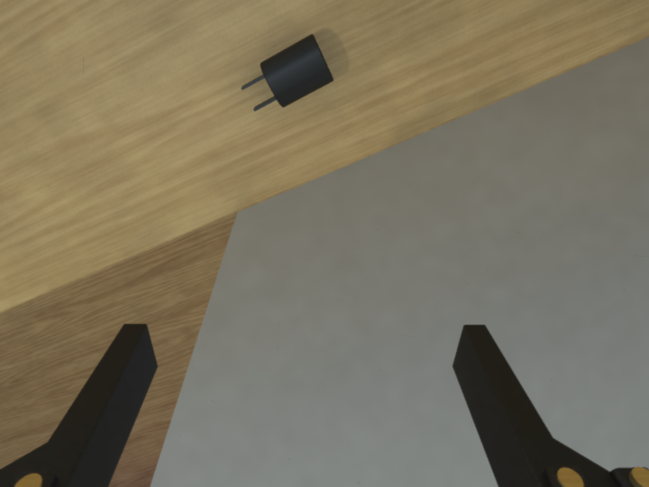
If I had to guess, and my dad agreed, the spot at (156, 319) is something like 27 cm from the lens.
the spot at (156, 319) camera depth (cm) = 113.6
